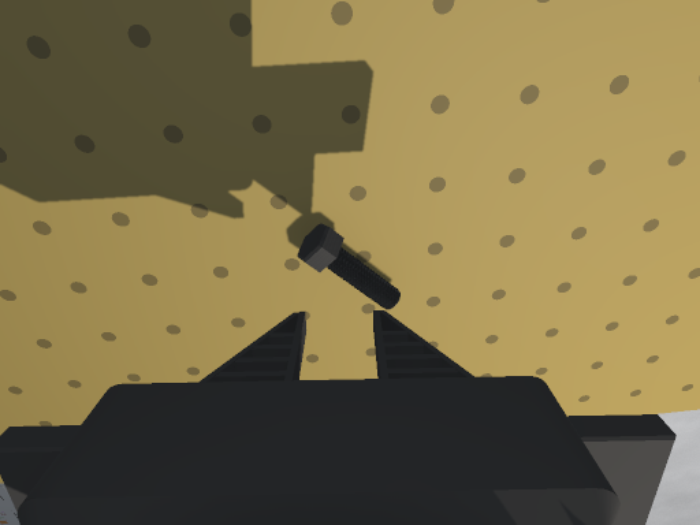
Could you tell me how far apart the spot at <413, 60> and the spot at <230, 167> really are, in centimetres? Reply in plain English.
approx 6.9 centimetres
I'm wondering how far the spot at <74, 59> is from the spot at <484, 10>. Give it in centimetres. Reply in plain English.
That's roughly 11.9 centimetres.
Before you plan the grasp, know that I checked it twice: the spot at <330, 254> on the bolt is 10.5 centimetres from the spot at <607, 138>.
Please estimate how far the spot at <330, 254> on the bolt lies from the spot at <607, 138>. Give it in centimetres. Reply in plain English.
Straight line: 10.5 centimetres.
